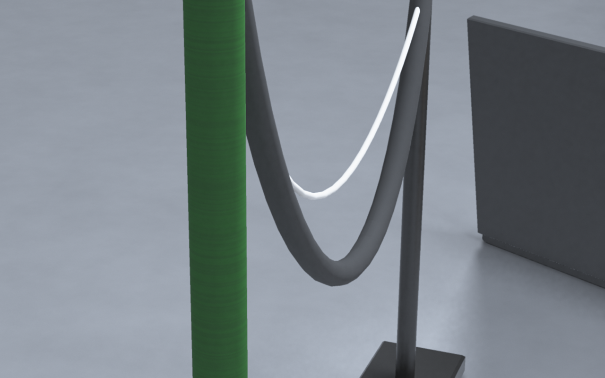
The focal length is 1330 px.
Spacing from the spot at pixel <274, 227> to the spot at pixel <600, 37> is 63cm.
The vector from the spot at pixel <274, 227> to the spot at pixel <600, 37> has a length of 63cm.
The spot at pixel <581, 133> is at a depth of 85cm.
